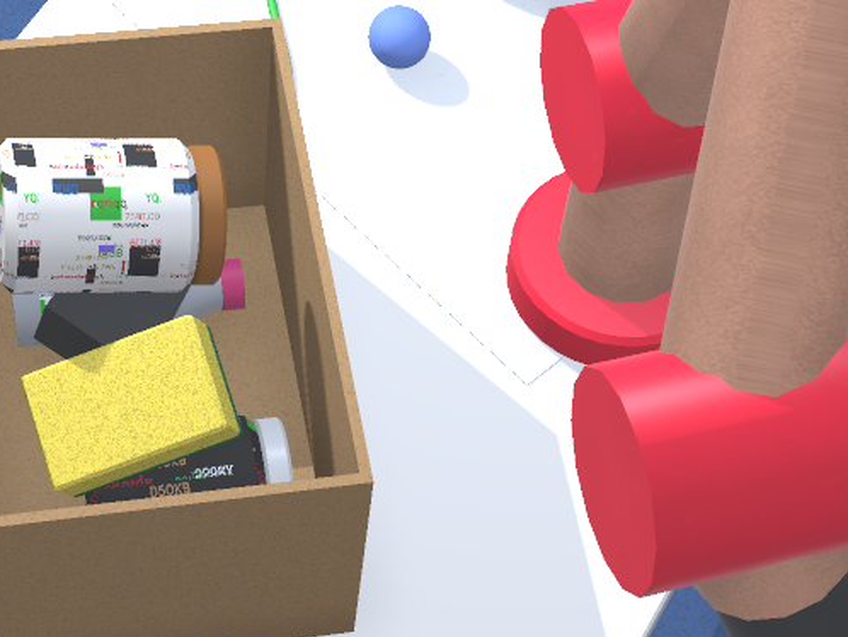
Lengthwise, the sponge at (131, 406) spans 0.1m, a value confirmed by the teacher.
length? 0.1m
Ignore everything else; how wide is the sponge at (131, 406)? approximately 0.07m
